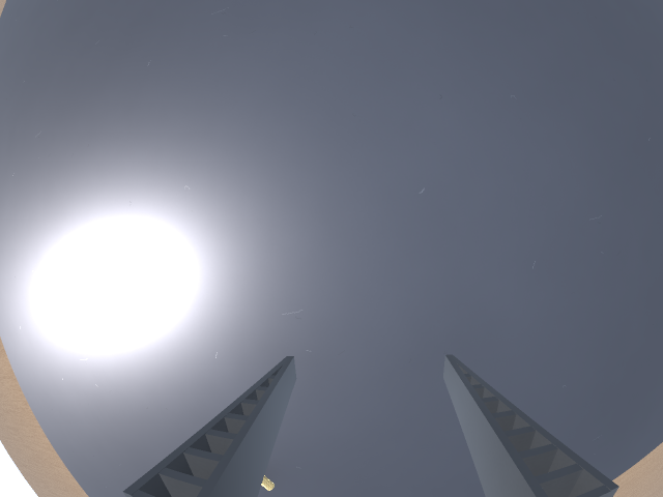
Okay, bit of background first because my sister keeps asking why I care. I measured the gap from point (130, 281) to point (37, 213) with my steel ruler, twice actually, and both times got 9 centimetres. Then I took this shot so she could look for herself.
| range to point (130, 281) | 12 centimetres |
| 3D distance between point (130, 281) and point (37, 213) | 9 centimetres |
